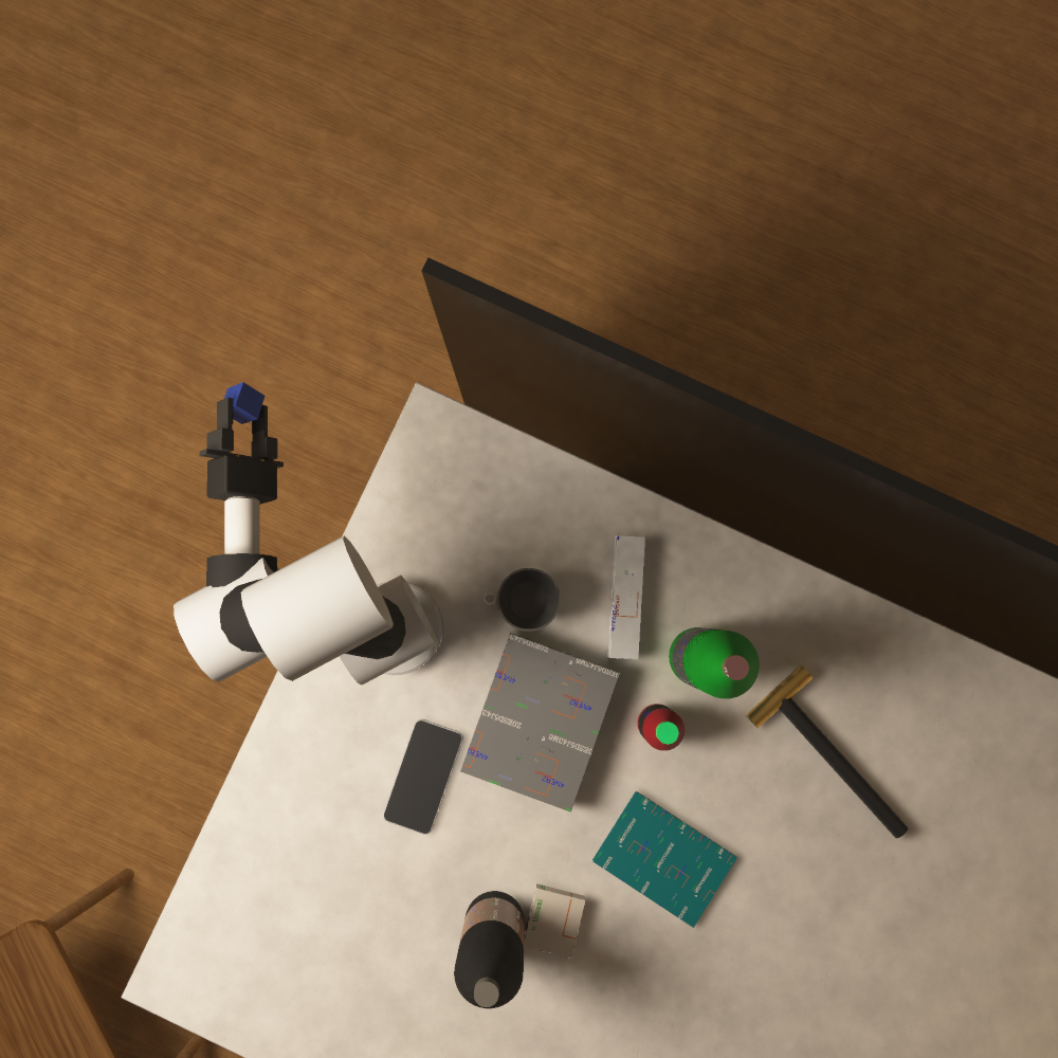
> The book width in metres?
0.12 metres, roughly.
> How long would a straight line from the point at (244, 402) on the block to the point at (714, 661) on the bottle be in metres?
Roughly 0.66 metres in a straight line.
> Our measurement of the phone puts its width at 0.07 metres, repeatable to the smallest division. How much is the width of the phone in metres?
That's given as 0.07 metres.
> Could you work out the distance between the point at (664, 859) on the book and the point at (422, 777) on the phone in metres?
Straight line: 0.36 metres.
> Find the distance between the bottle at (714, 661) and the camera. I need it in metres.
It's 1.32 metres away.
